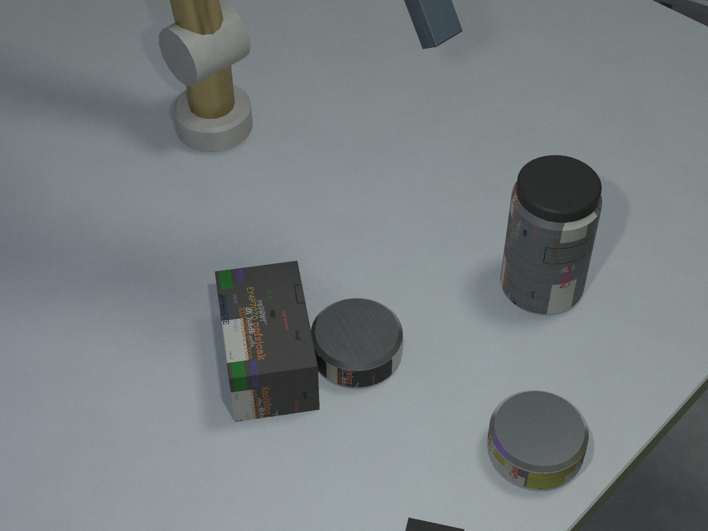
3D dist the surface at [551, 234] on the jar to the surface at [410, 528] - 12 inches
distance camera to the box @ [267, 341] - 41 inches
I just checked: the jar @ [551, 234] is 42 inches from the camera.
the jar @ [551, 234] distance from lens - 42 inches
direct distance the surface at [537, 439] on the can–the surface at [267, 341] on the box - 10 inches
